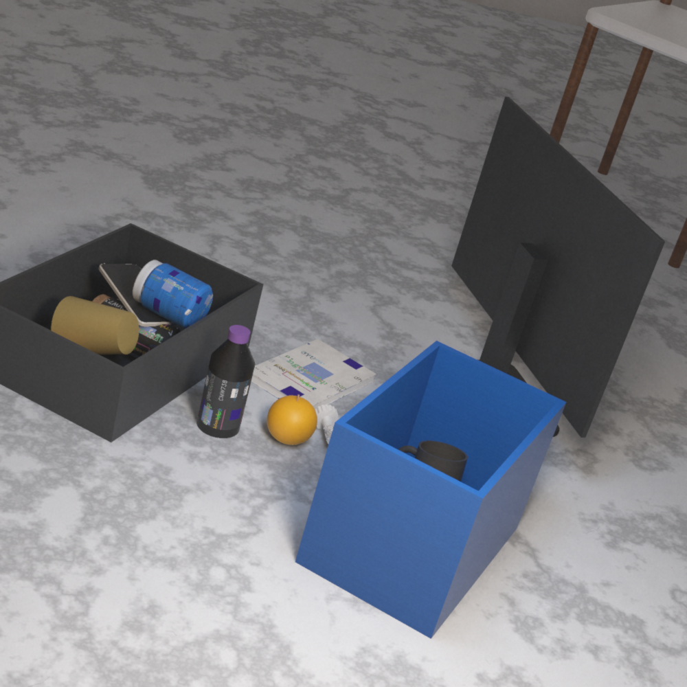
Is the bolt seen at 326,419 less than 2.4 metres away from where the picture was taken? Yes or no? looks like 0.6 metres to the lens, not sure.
Yes
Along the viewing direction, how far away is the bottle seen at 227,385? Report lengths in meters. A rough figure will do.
1.7 metres
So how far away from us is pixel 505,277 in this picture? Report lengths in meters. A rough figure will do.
2 metres
